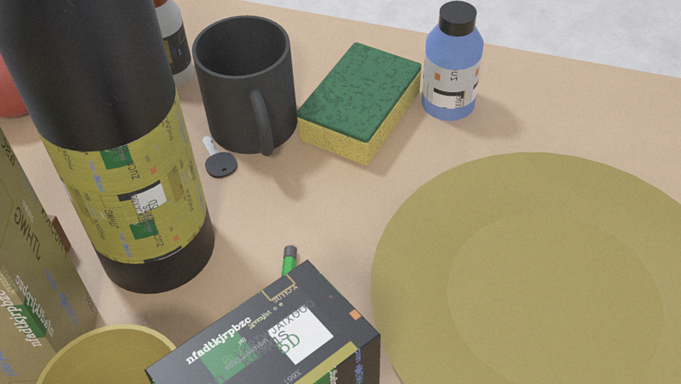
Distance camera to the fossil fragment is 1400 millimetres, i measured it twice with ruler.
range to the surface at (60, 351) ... 434 millimetres.
